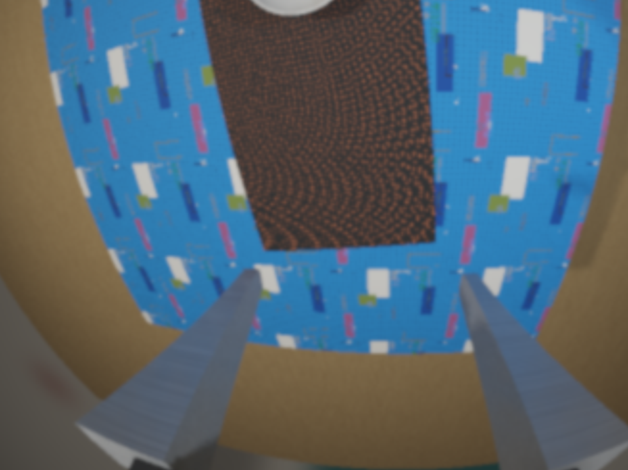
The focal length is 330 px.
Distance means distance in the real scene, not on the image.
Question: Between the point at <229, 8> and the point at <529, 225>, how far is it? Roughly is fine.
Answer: 23 inches

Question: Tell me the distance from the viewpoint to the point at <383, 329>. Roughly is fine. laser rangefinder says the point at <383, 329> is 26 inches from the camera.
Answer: 26 inches

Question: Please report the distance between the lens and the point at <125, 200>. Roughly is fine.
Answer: 24 inches

